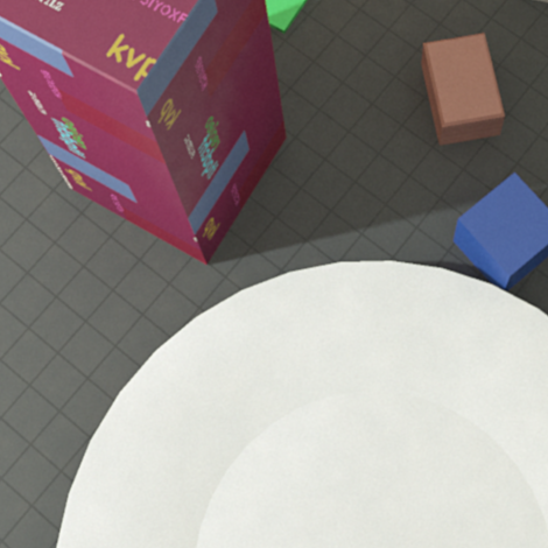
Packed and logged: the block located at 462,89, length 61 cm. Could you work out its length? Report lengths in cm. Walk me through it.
61 cm can't be right, so I'll go by the picture.
Depth: about 59.7 cm
Edges: (451, 38), (473, 138)
Apparent size = sqrt((473 - 451)^2 + (138 - 38)^2) = 102 px
Focal length: about 1300 px
Actual size = depth * apparent size / focal length = 59.7 * 102 / 1300 = 4.7 cm
